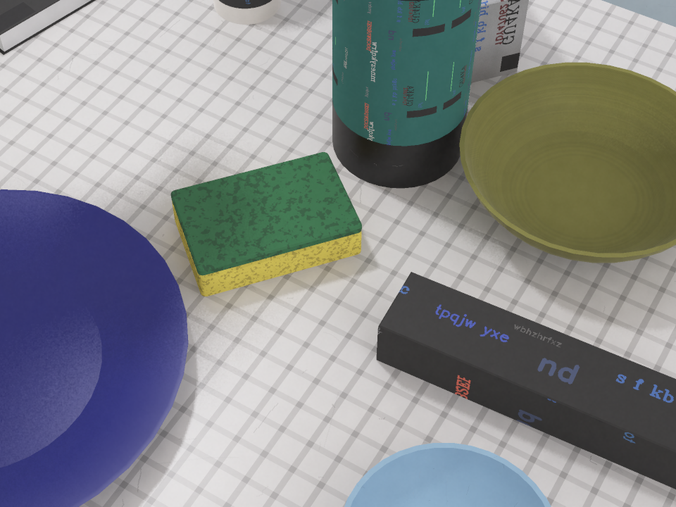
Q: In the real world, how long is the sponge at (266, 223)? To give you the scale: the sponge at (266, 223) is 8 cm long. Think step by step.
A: Actual size = 8.0 cm (from the question)
There's nothing to calculate: the length is 8.0 cm.
